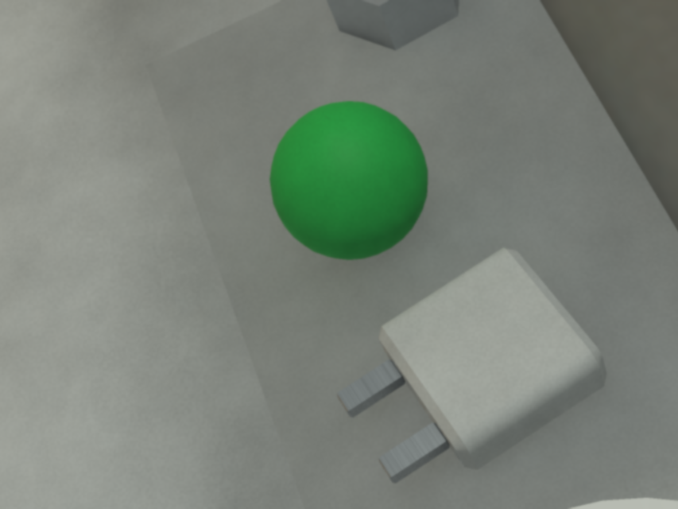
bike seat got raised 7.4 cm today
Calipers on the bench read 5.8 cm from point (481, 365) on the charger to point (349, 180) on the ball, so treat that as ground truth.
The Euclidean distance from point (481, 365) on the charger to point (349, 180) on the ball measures 5.8 cm.
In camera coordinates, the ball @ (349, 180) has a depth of 33.5 cm.
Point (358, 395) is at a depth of 33.2 cm.
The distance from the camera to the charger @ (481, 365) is 31.9 cm.
